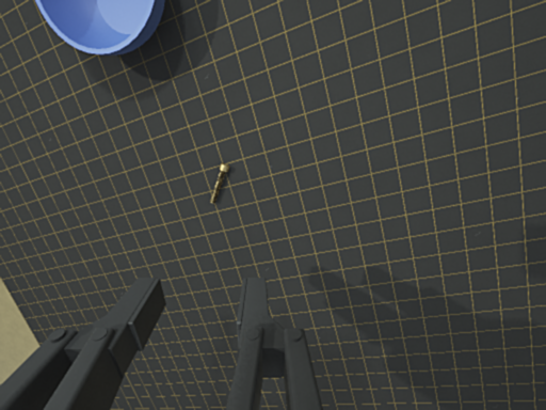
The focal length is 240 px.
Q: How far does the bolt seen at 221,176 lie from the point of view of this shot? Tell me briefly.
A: Approximately 19.9 centimetres.
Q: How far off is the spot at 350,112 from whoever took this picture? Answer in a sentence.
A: That's 17.4 centimetres.
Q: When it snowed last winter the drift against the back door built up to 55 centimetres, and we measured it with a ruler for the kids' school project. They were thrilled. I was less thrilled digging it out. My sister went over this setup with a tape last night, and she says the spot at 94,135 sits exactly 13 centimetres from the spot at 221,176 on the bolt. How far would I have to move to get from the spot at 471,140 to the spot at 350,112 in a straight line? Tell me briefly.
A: 8.7 centimetres
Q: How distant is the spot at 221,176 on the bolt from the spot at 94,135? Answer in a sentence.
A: The answer is 13 centimetres.
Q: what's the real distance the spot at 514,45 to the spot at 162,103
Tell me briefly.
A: Straight line: 25.3 centimetres.
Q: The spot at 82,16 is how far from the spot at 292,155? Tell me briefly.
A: 19.3 centimetres
